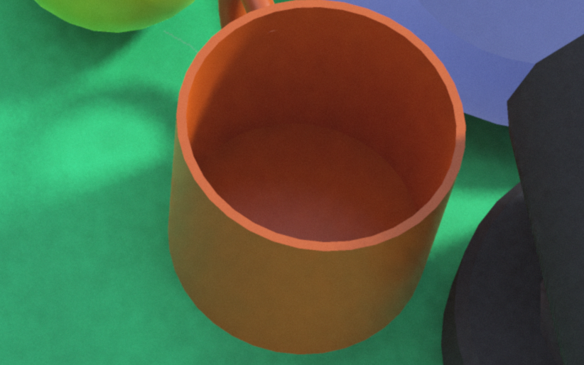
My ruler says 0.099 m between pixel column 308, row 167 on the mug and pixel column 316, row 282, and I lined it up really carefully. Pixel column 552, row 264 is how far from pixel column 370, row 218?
0.132 m
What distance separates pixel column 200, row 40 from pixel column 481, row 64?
0.116 m
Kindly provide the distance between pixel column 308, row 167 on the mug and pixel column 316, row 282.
0.099 m
